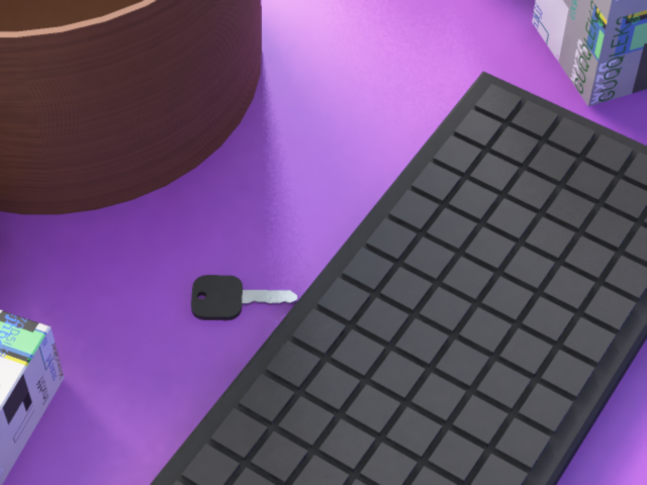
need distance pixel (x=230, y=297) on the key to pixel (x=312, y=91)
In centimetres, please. They're about 12.8 centimeters apart.
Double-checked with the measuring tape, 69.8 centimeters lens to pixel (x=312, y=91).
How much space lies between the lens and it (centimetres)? 69.8 centimeters from the camera.
